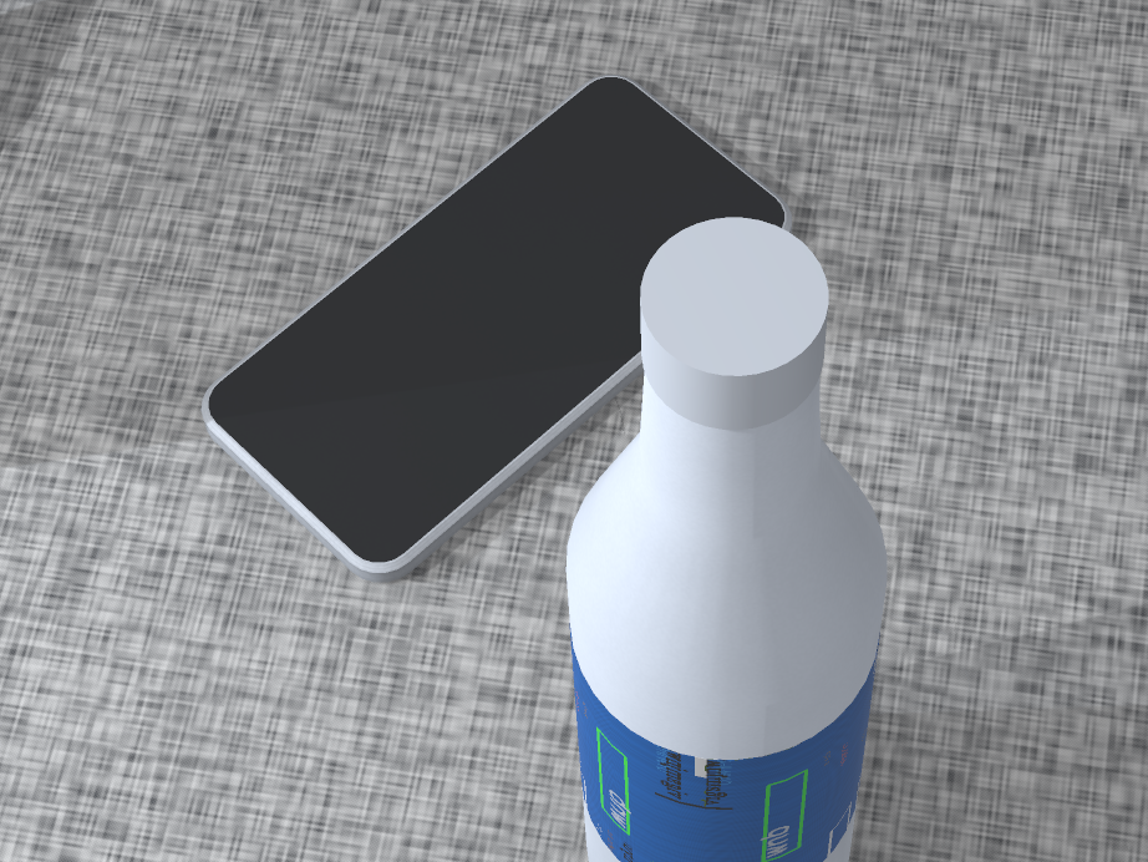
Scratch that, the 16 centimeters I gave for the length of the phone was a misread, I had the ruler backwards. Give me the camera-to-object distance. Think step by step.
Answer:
Actual span: about 14.8 cm
Endpoints: (280, 503), (706, 138)
Apparent span = sqrt((706 - 280)^2 + (503 - 138)^2) = 561 px
Focal length: about 2880 px
Depth = focal length * actual span / apparent span = 2880 * 14.8 / 561 = 76.0 cm
